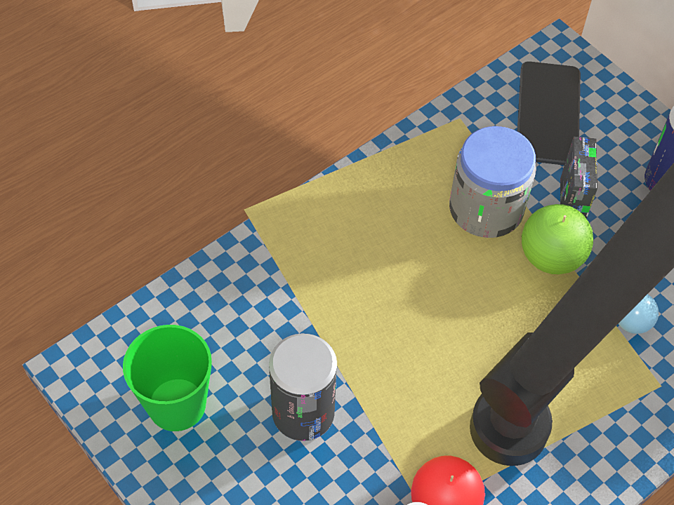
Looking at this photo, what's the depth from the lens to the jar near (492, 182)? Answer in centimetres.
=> 125 cm
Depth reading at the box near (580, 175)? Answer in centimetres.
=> 128.7 cm
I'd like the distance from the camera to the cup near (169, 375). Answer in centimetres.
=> 122.3 cm
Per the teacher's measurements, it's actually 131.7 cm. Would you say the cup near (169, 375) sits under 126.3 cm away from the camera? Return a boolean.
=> False
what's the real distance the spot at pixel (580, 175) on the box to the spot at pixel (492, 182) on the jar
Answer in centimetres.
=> 11.9 cm
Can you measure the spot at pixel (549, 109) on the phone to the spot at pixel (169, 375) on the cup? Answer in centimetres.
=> 62.6 cm
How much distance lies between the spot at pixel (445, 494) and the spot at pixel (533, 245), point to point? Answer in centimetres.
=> 34 cm
